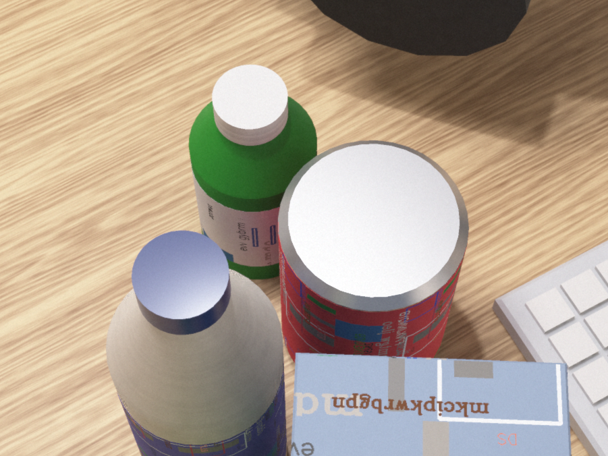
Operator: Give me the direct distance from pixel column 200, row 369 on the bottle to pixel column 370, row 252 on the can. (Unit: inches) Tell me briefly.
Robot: Around 4 inches, point to point.
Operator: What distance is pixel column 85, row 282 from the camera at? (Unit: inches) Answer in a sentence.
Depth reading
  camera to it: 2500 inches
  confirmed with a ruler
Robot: I think there's been a mix-up: it looks like 24.2 inches, not 2500 inches.
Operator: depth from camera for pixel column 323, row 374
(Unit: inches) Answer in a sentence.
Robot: The depth is 16.2 inches.
